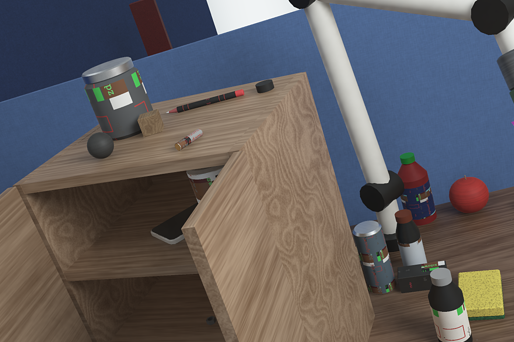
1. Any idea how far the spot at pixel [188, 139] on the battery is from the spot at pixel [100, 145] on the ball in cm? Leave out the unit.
13.2
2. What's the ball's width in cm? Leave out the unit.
3.5
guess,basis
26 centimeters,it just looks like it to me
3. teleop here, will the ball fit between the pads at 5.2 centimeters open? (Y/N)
Y
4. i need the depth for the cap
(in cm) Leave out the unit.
91.6
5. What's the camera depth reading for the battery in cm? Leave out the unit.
79.6
